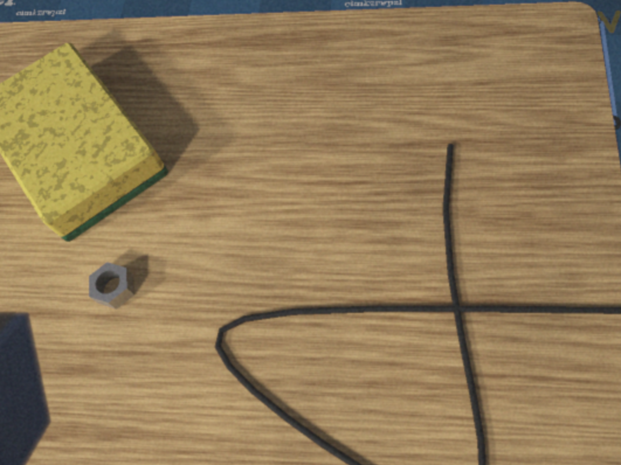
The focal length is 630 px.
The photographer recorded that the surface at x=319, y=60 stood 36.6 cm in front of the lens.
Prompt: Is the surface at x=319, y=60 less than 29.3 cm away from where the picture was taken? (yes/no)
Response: No.

